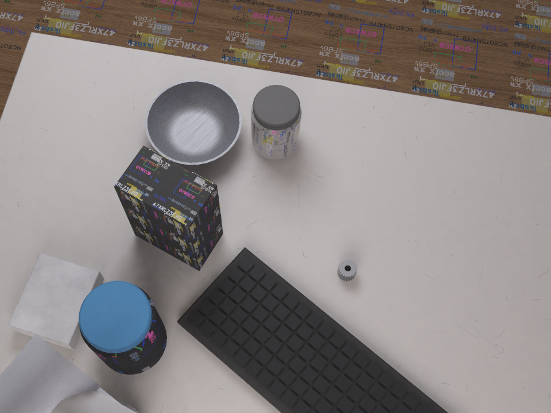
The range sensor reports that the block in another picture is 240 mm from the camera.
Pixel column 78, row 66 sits 1116 mm from the camera.
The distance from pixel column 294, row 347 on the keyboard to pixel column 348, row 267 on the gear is 128 mm.
